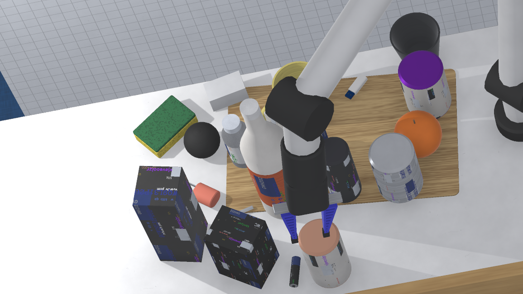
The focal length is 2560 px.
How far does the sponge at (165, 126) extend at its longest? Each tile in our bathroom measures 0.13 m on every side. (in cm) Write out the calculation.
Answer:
Depth ≈ 427.5 cm
Endpoints: (144, 146), (186, 106)
Span in the image = √((186 - 144)² + (146 - 106)²) = 58 px
Physical span = depth × span in the image / focal length = 427.5 × 58 / 2560 = 9.7 cm
